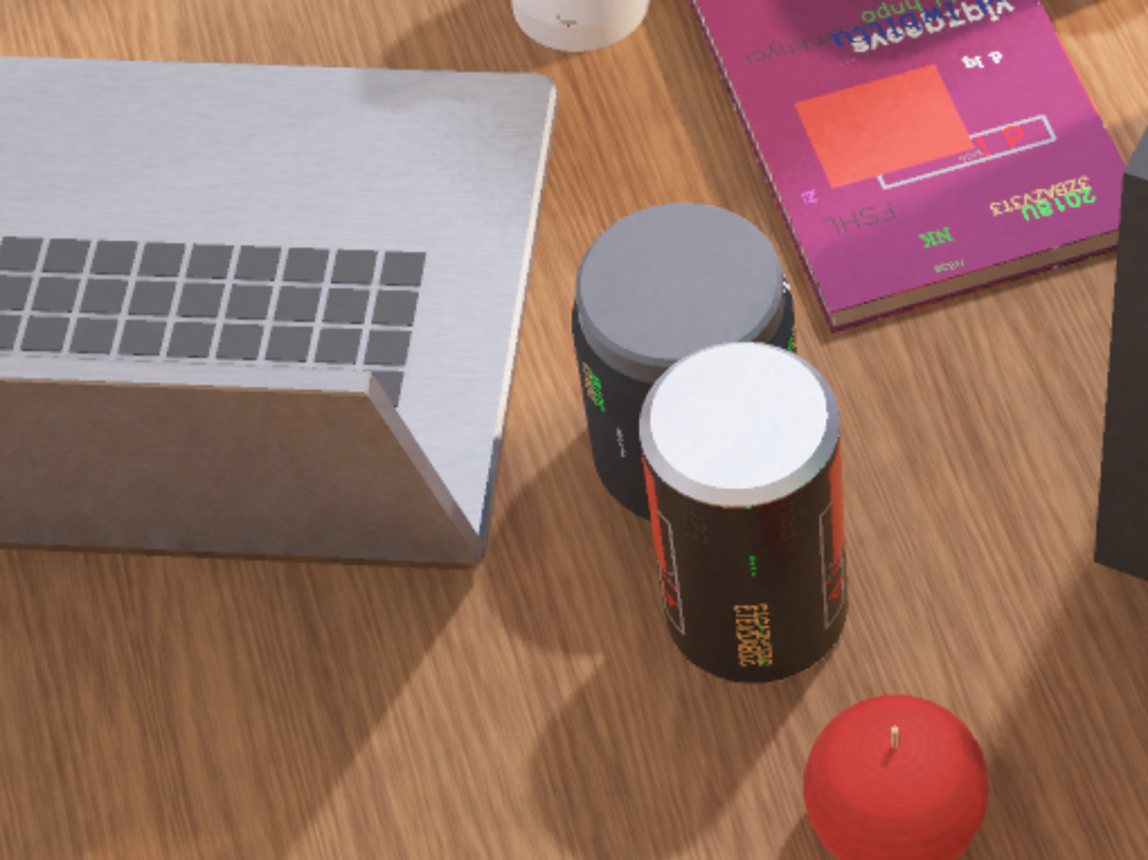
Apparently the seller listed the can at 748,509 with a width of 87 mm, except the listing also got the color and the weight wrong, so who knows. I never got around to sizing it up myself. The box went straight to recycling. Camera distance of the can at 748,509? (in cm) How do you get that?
Physical span ≈ 6.4 cm
Endpoints: (652, 519), (843, 507)
Span in pixels = sqrt((843 - 652)^2 + (519 - 507)^2) = 191 px
Focal length ≈ 3080 px
Depth = focal length * physical span / span in pixels = 3080 * 6.4 / 191 = 103.2 cm
